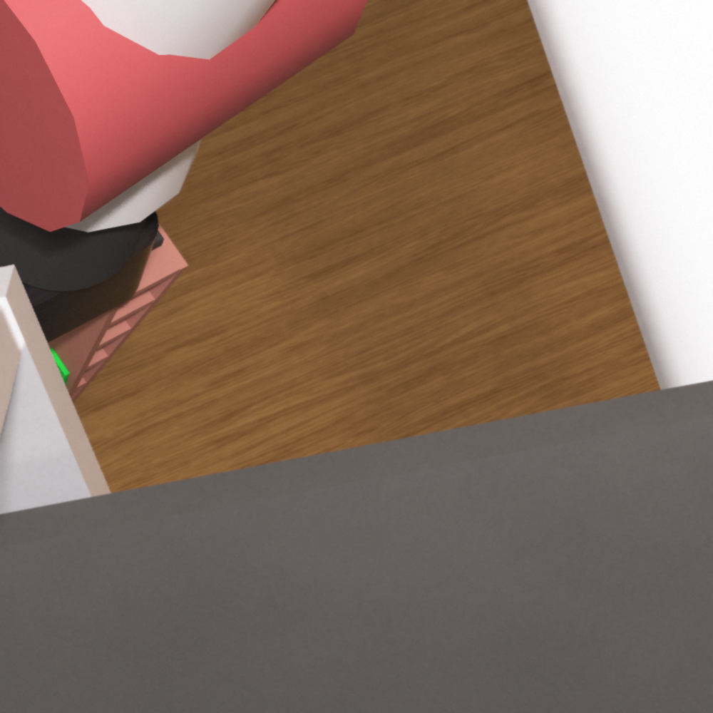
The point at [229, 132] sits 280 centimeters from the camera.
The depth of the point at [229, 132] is 280 centimeters.
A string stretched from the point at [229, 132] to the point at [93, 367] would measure 204 centimeters.
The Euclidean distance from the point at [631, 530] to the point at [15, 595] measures 9 centimeters.
